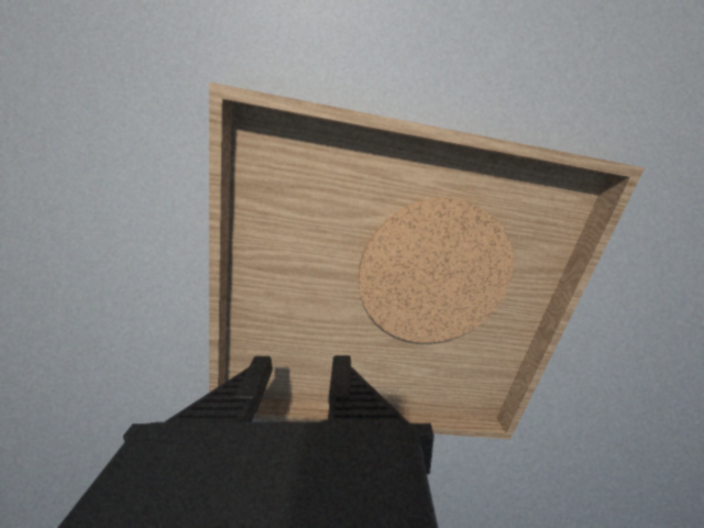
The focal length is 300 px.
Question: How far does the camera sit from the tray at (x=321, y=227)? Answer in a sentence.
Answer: The tray at (x=321, y=227) sits about 0.158m away.

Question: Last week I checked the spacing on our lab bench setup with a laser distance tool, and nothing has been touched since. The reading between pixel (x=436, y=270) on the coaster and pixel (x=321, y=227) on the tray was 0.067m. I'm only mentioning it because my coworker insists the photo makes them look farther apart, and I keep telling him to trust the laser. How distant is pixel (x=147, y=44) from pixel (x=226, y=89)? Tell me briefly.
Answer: 0.043m

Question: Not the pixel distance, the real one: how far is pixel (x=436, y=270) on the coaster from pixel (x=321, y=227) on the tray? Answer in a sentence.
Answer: That's given as 0.067m.

